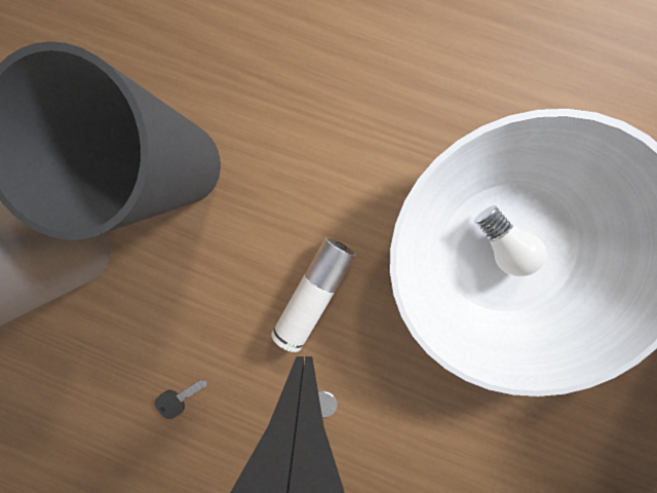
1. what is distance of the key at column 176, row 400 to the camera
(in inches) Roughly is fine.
9
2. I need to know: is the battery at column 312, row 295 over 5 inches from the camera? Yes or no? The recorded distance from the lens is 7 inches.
Yes
